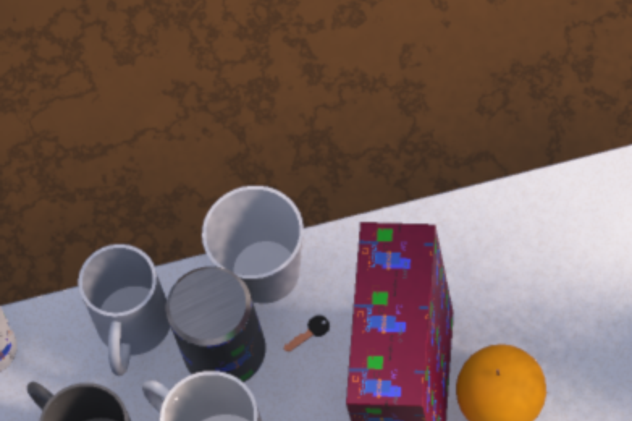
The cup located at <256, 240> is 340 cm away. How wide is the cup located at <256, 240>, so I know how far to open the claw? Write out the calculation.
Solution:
Depth ≈ 340.0 cm (your figure)
Edge pixels: (219, 199), (298, 278)
Span in the image = √((298 - 219)² + (278 - 199)²) = 112 px
Focal length ≈ 3910 px
Physical span = depth · span in the image / focal length = 340.0 · 112 / 3910 = 9.7 cm
